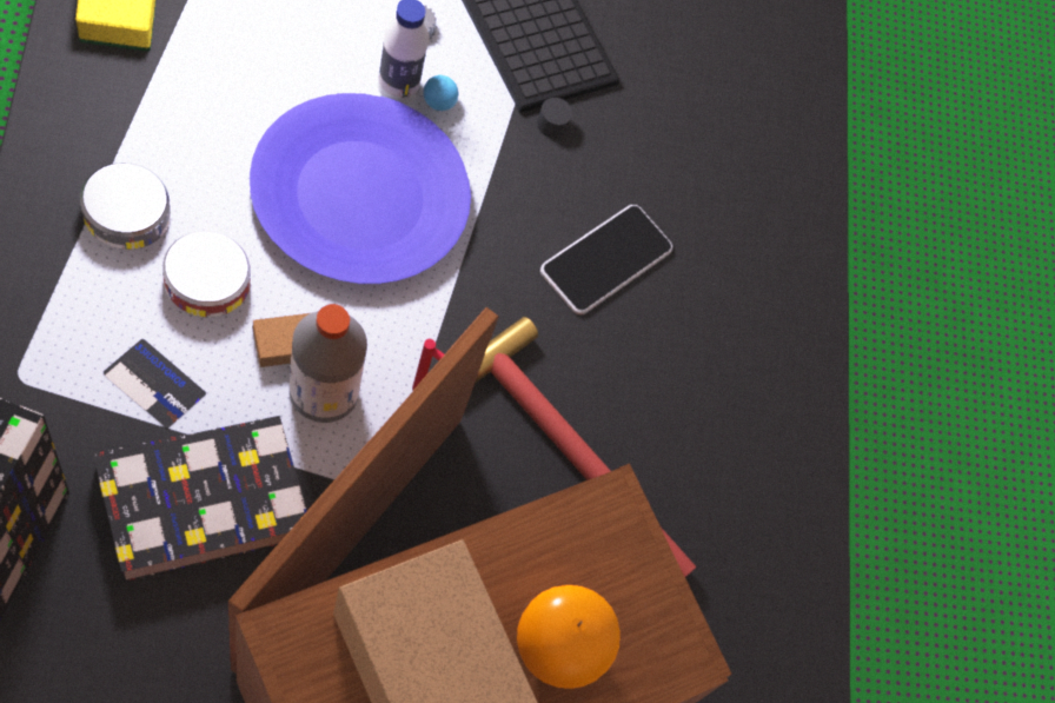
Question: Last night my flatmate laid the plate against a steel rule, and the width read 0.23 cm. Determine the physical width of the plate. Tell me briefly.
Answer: That 0.23 cm doesn't fit this picture. I'd estimate 0.23 meters.

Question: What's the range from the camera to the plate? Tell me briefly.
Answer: Maybe 1.6 meters.

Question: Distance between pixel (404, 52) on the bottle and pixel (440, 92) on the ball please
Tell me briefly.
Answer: About 0.08 meters, straight-line.

